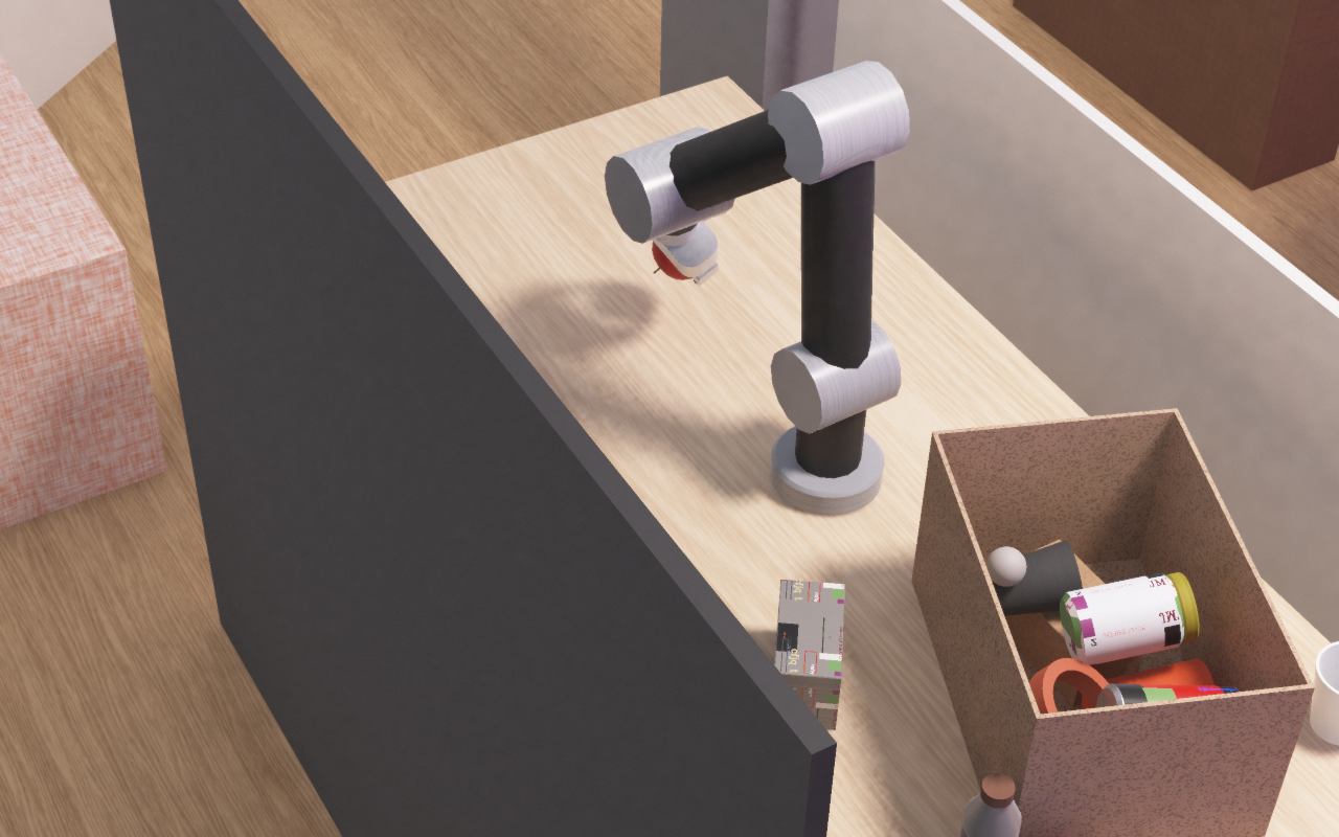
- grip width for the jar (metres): 0.07
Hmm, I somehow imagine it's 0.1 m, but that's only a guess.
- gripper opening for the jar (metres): 0.07
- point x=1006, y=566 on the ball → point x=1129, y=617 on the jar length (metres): 0.13
